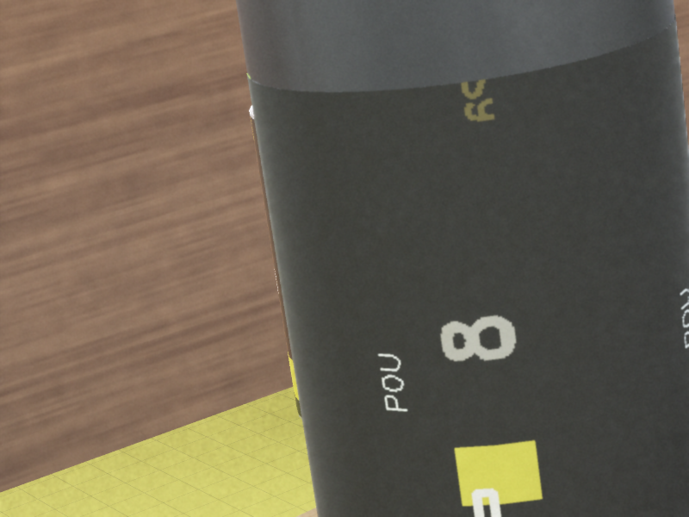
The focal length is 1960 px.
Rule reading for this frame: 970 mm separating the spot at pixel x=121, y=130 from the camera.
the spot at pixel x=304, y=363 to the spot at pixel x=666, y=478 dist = 77 mm
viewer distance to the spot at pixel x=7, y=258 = 946 mm
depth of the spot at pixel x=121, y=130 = 970 mm
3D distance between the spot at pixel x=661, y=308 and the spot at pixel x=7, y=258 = 603 mm
